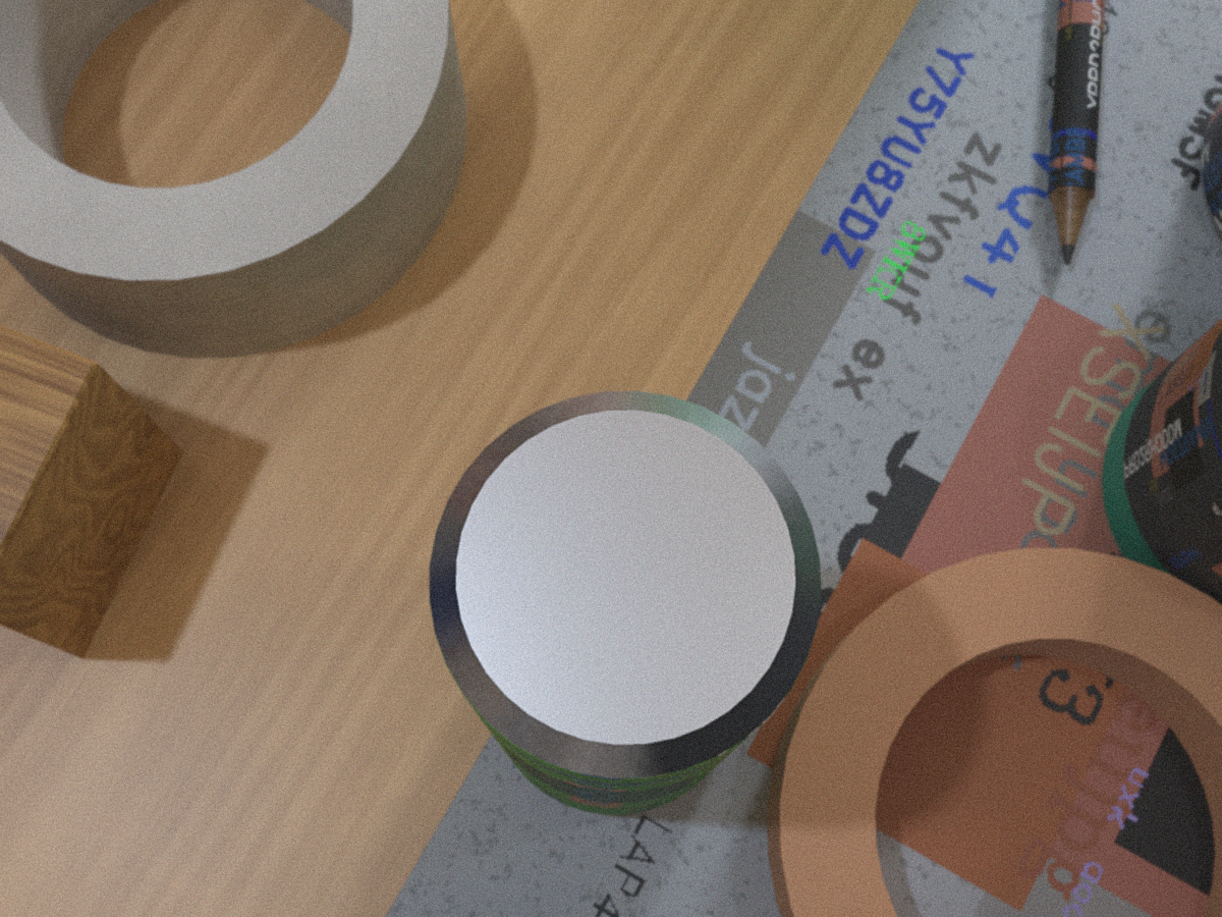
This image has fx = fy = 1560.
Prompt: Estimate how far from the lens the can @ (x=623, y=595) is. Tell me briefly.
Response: It's about 20.5 centimetres away.

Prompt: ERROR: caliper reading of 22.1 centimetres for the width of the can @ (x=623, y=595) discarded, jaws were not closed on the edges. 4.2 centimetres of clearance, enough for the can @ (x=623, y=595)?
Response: No

